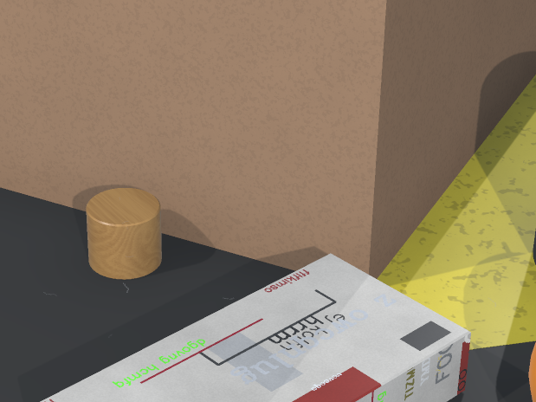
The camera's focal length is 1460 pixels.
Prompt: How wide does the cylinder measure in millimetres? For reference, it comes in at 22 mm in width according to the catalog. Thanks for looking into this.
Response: It's 22 mm, as stated.

